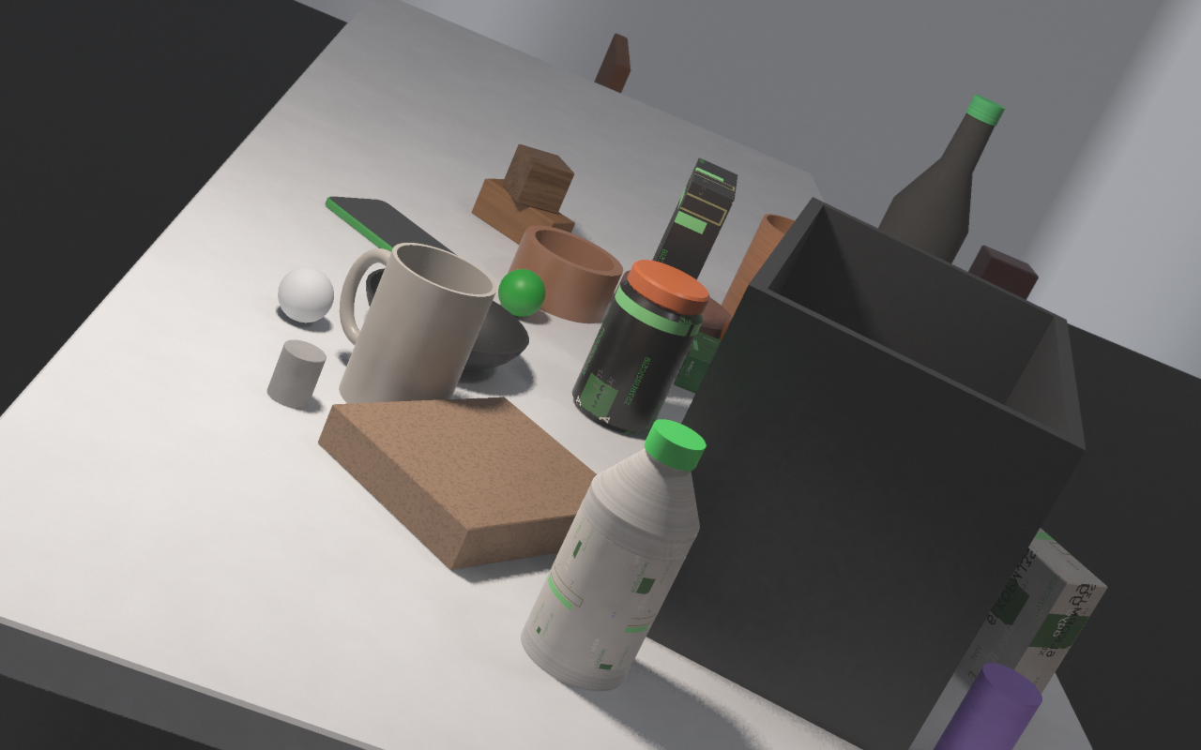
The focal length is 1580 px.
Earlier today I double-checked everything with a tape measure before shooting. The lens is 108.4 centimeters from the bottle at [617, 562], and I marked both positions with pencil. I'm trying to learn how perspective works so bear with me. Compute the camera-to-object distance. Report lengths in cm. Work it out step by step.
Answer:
Distance = 108.4 cm, as given
There's nothing to calculate: the depth is 108.4 cm.
